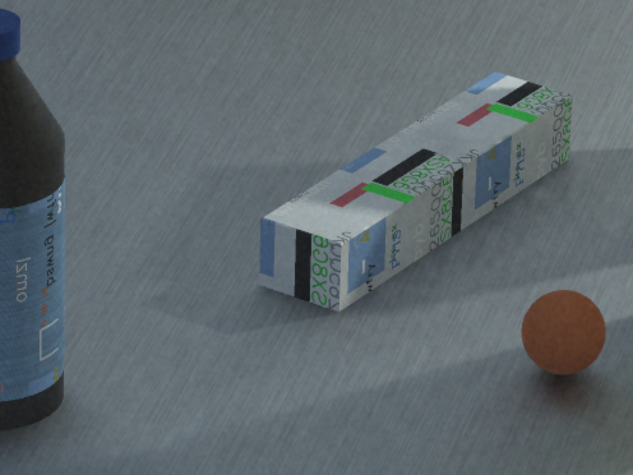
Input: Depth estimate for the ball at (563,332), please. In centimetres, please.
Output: 235 cm
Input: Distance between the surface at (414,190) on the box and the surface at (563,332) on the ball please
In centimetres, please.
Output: 14 cm
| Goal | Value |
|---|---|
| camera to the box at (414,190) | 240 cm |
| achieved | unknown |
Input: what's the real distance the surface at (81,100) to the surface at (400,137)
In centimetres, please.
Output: 20 cm
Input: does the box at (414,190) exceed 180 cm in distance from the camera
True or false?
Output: true
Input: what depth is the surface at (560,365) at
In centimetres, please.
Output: 235 cm
